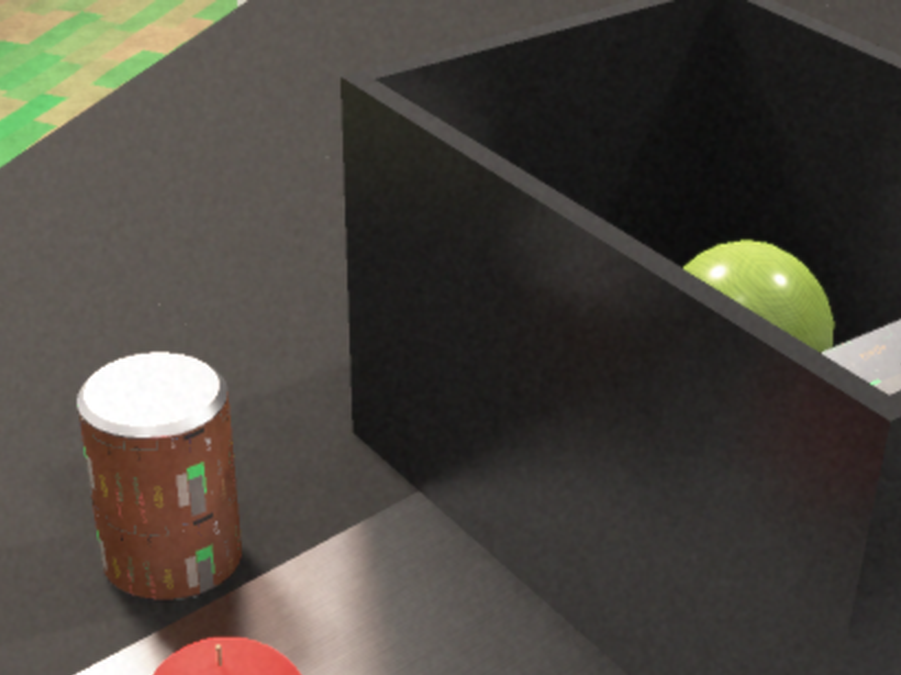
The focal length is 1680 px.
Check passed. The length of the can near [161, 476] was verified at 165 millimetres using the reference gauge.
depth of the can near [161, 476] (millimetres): 1073
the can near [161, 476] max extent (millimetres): 165
